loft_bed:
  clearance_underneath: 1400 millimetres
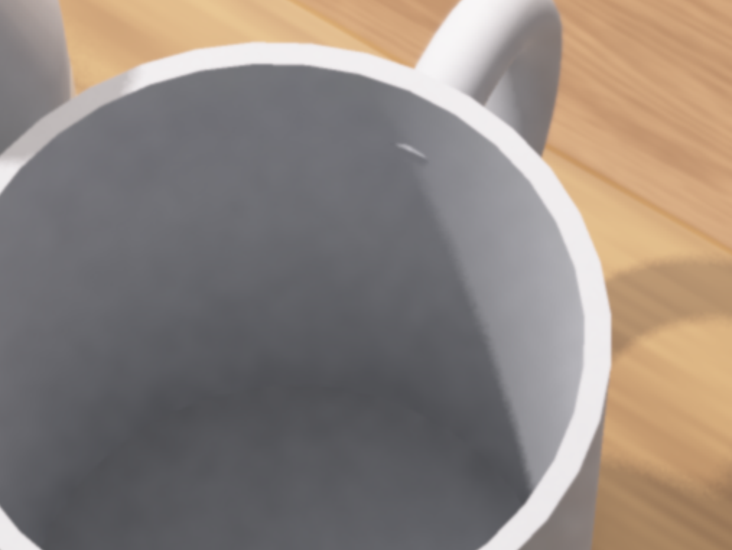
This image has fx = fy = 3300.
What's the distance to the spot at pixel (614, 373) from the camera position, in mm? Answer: 475 millimetres
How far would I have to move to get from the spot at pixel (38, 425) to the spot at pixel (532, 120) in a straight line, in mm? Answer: 78 millimetres
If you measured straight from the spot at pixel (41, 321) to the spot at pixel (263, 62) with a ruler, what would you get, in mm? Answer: 49 millimetres
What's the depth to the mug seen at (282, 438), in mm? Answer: 466 millimetres
